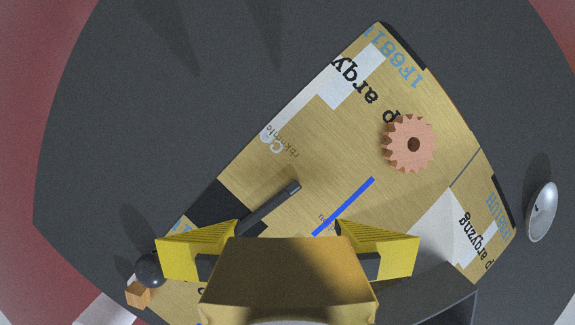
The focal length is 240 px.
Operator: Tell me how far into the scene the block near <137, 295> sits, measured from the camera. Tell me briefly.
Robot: Maybe 0.223 m.
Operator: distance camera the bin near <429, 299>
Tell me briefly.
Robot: Depth: 0.201 m.
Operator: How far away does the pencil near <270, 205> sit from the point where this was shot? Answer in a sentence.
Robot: It's roughly 0.22 m from the lens.
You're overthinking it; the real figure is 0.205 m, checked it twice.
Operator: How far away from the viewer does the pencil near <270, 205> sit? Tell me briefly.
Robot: 0.205 m from the camera.
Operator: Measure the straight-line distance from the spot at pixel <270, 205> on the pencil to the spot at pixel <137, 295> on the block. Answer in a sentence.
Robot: It comes to 0.188 m.
